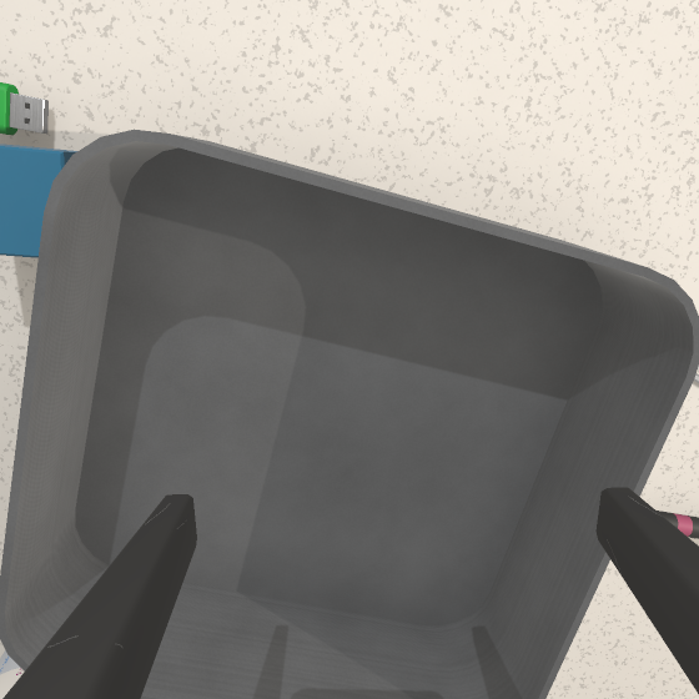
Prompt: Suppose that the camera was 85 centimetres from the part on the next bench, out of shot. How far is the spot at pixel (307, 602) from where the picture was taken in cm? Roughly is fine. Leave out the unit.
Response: 30

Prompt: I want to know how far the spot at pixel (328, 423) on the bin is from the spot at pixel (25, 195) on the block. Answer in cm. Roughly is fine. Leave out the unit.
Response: 15

